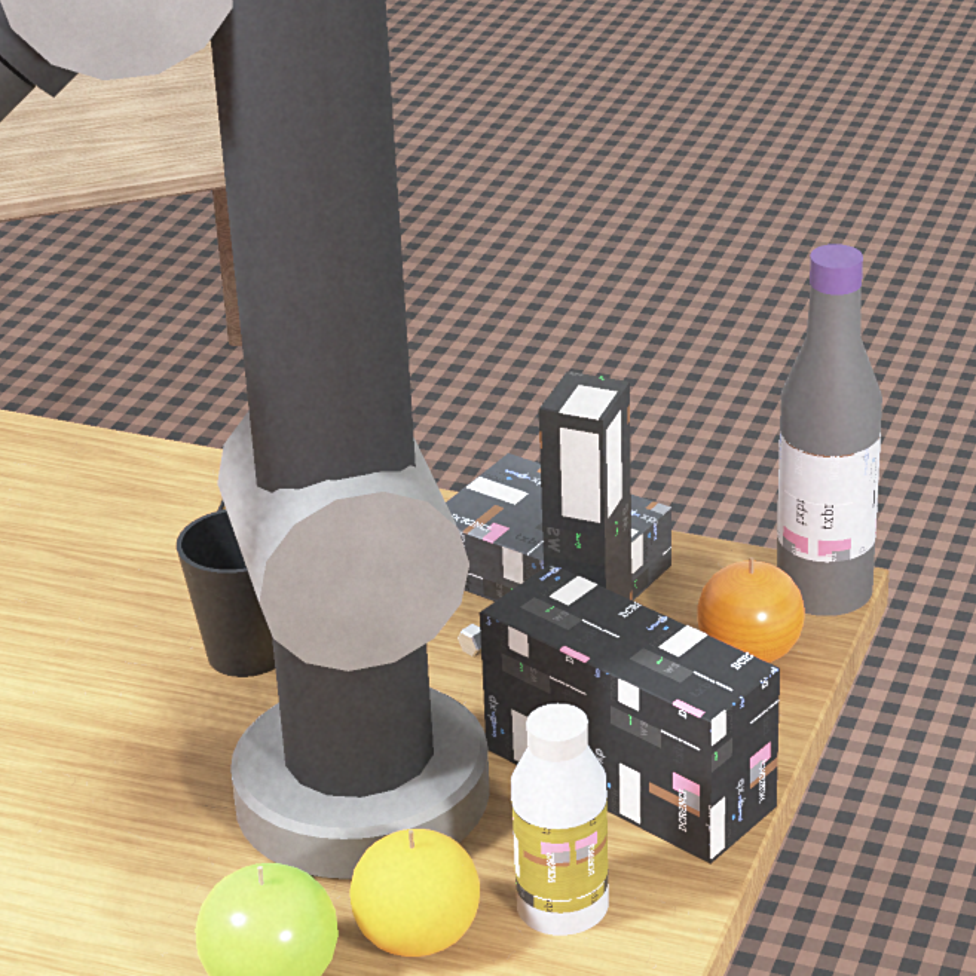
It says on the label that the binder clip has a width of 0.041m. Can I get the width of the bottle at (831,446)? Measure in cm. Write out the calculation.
Distance ≈ 149.2 cm
Edges: (781, 428), (880, 431)
Size in pixels = √((880 − 781)² + (431 − 428)²) = 99 px
Focal length ≈ 2540 px
Real size = distance × size in pixels / focal length = 149.2 × 99 / 2540 = 5.8 cm
